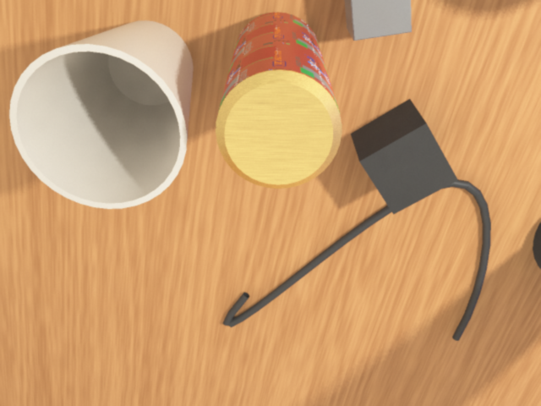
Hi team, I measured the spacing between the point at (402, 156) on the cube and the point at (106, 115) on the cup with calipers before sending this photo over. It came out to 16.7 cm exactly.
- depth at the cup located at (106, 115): 30.1 cm
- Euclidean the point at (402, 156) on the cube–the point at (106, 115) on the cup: 16.7 cm
